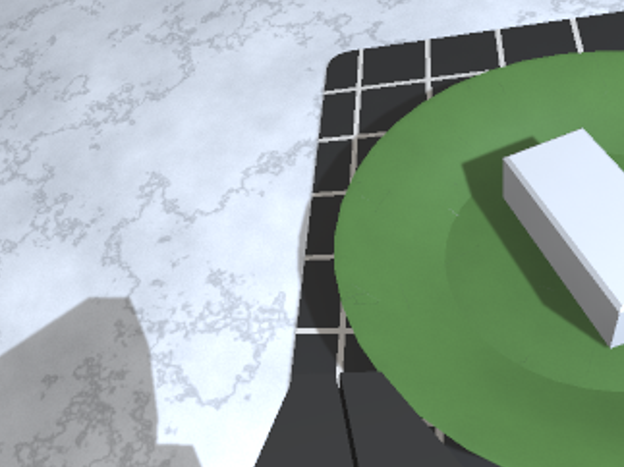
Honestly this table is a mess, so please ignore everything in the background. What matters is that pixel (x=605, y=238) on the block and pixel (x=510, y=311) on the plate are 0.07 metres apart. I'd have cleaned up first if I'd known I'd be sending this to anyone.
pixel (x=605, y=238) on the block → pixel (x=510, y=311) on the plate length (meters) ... 0.07
